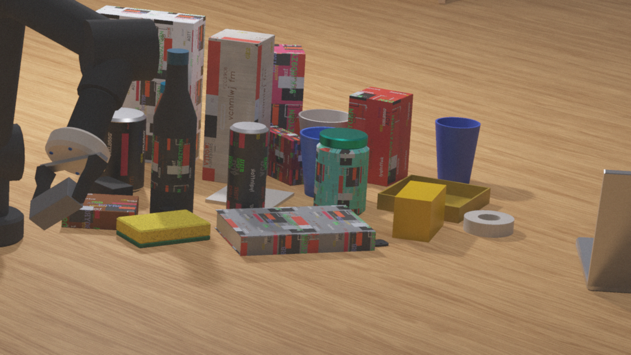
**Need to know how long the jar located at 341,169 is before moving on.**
About 0.11m.

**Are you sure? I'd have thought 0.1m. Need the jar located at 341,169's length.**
About 0.11m.

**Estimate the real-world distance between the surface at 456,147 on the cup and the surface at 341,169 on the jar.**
About 0.26m.

